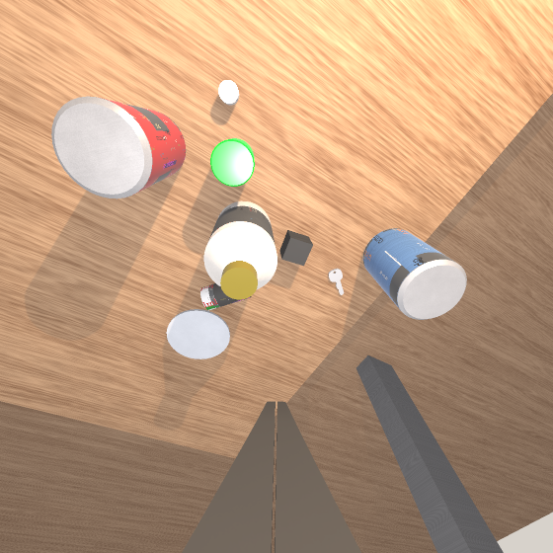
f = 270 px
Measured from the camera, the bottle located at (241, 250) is 23.2 centimetres away.
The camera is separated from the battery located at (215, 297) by 35.6 centimetres.
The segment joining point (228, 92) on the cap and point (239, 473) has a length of 30.4 centimetres.
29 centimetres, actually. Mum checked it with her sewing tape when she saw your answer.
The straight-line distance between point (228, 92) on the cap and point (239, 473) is 29 centimetres.
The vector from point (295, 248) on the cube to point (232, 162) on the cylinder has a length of 12.1 centimetres.
